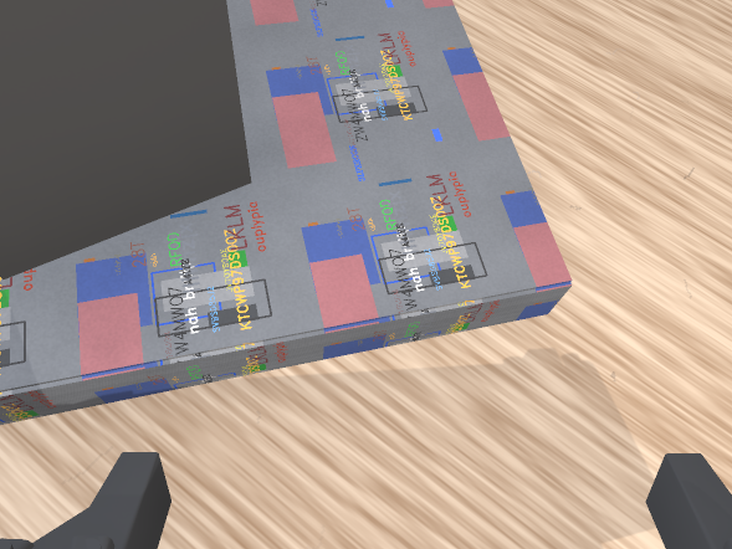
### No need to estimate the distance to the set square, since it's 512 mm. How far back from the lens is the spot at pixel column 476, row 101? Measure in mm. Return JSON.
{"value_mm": 179}

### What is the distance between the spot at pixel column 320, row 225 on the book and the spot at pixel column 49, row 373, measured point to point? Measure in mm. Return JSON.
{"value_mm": 69}

